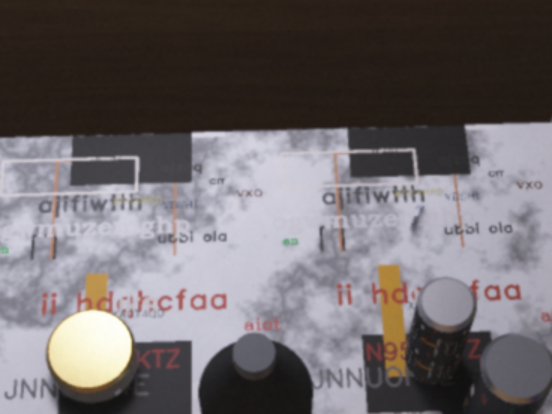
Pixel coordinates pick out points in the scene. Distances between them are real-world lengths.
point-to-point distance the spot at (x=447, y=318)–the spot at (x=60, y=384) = 367 millimetres
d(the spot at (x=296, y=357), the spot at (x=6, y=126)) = 900 millimetres
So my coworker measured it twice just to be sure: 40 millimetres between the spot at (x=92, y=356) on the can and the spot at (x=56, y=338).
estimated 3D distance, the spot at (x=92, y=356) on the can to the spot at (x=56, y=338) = 40 millimetres
